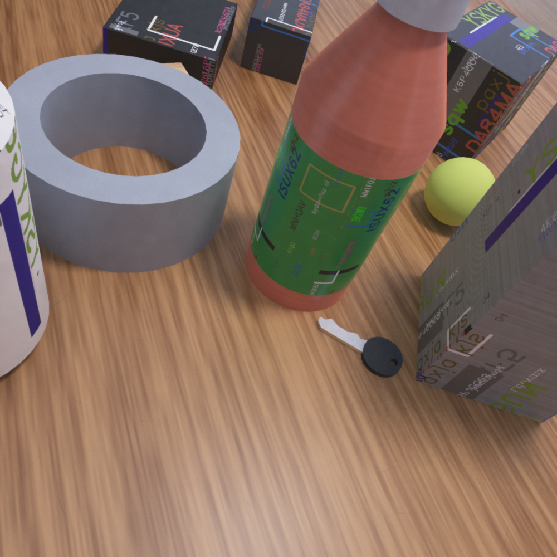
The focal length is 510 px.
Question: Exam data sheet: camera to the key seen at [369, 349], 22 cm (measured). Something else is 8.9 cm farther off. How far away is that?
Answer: That would be 30.9 cm.

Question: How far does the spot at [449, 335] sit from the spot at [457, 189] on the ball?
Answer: The straight-line distance between the spot at [457, 189] on the ball and the spot at [449, 335] is 9.4 cm.

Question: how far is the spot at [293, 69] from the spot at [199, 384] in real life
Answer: A straight line from the spot at [199, 384] to the spot at [293, 69] would be 22.2 cm long.

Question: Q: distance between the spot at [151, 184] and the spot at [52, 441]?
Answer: A string stretched from the spot at [151, 184] to the spot at [52, 441] would measure 9.7 cm.

